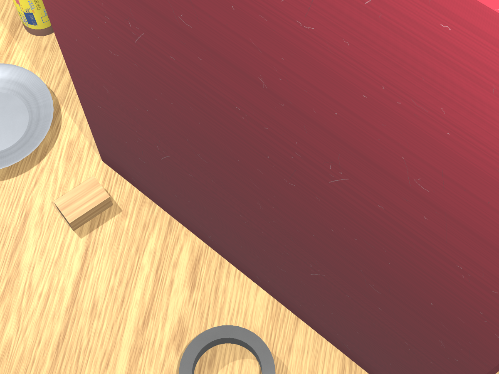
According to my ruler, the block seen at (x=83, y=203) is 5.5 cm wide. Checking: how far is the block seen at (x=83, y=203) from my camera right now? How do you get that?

Real size = 5.5 cm, as given
Endpoints: (63, 216), (104, 189)
Size in the image = sqrt((104 - 63)^2 + (216 - 189)^2) = 49 px
Focal length ≈ 760 px
Distance from the camera = focal length * real size / size in the image = 760 * 5.5 / 49 = 85.3 cm
